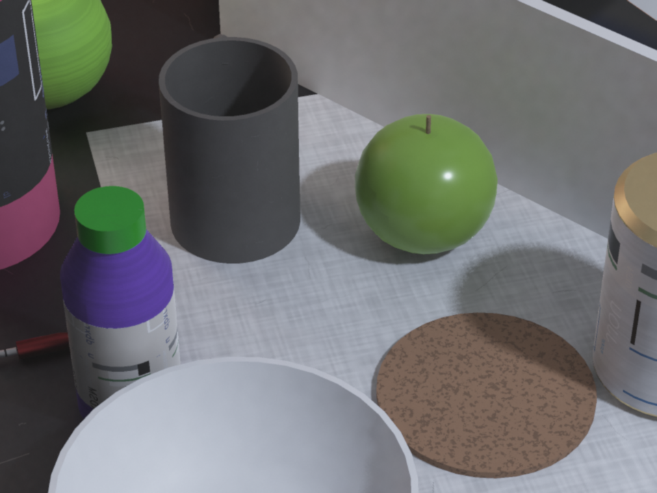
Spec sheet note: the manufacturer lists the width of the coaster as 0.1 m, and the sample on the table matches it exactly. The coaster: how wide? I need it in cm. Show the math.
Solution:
Real size ≈ 10.0 cm (from the question)
Answer: 10.0 cm
